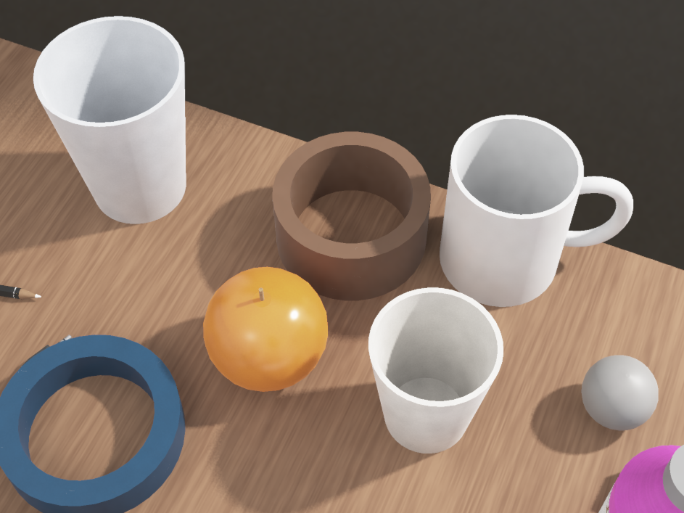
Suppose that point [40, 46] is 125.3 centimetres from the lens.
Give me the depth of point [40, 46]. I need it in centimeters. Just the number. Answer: 125.3
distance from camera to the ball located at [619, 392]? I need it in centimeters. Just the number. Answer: 59.5
